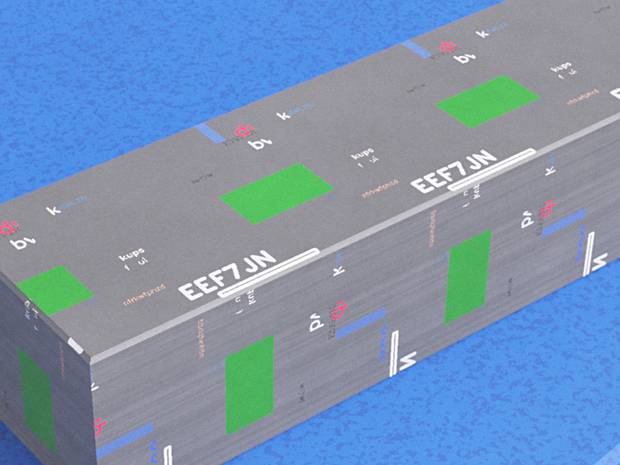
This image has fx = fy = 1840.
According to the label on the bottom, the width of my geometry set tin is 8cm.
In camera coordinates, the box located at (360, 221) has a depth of 33.7cm.
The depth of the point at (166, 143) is 35.6cm.
